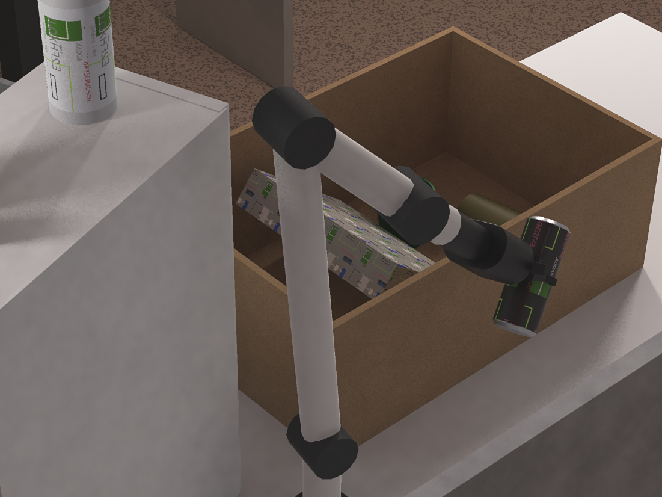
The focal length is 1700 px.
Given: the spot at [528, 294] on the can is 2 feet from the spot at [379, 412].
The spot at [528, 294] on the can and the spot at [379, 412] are 2 feet apart.
